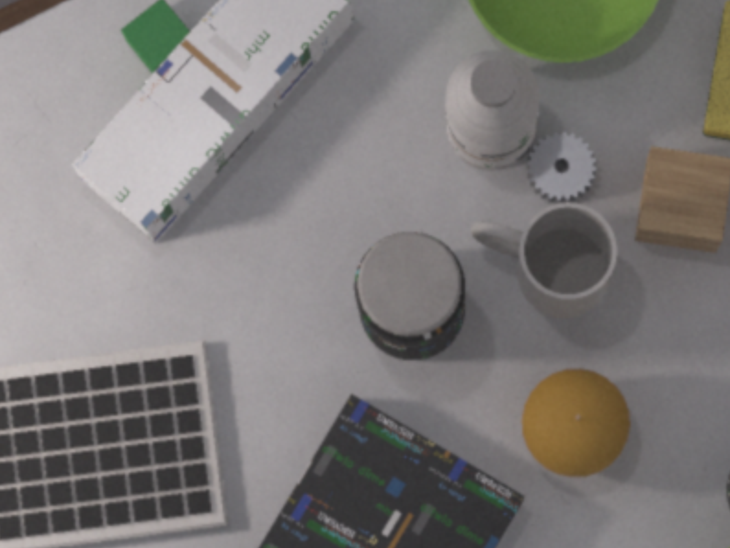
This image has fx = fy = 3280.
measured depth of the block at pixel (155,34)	230 centimetres
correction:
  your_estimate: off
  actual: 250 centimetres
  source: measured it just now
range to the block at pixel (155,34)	250 centimetres
